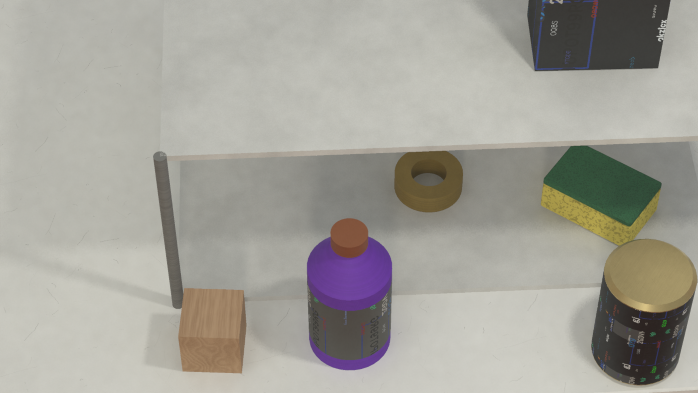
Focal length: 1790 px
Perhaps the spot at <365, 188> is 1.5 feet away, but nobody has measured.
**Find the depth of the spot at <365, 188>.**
Roughly 5.3 feet.

